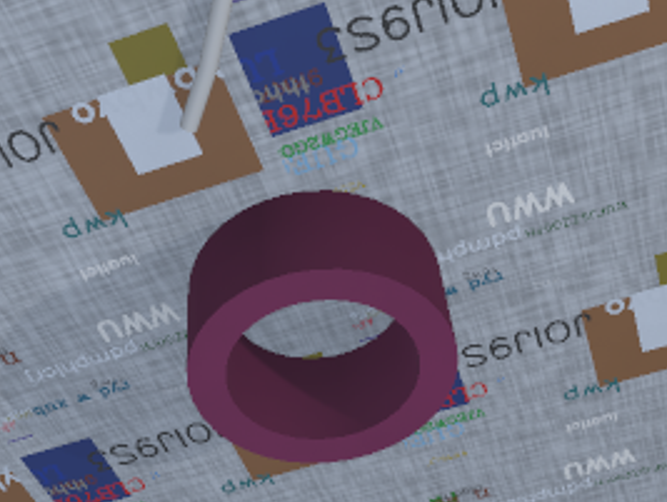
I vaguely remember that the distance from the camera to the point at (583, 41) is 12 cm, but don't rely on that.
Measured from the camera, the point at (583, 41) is 44 cm away.
